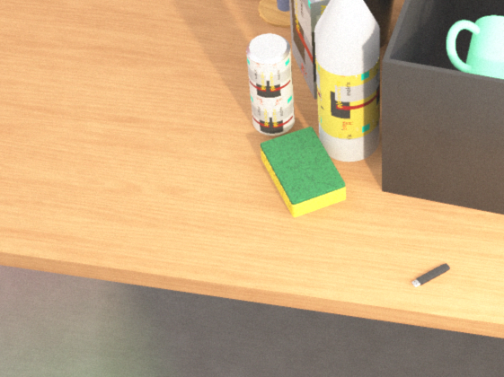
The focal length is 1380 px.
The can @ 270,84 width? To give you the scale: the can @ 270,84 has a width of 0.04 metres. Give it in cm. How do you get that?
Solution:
Real size ≈ 4.0 cm (as stated)
There's nothing to calculate: the width is 4.0 cm.
